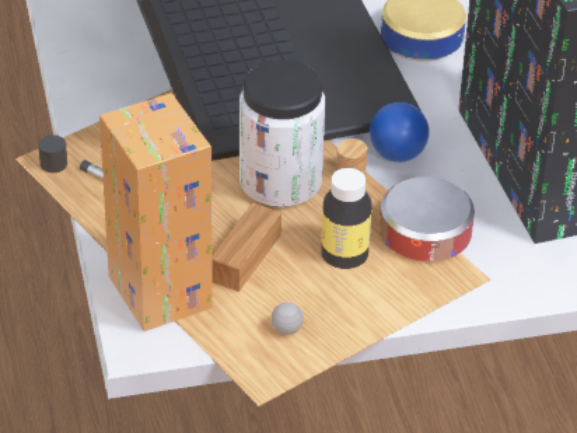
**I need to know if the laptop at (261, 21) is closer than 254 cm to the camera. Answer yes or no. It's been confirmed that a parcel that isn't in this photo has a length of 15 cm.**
Yes

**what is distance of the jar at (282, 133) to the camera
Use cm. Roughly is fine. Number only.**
182

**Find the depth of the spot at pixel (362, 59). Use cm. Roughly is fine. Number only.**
203

